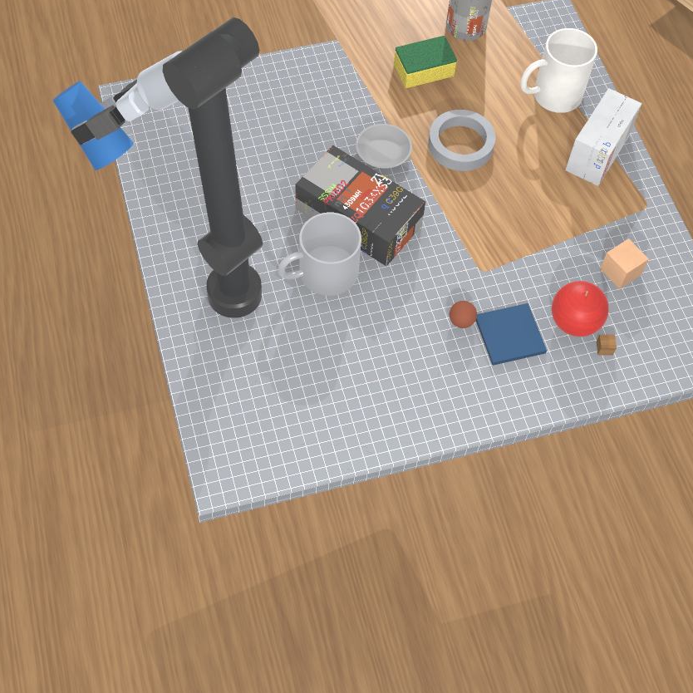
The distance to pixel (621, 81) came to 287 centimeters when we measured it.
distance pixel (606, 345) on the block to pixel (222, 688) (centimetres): 99
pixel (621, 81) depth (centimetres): 287
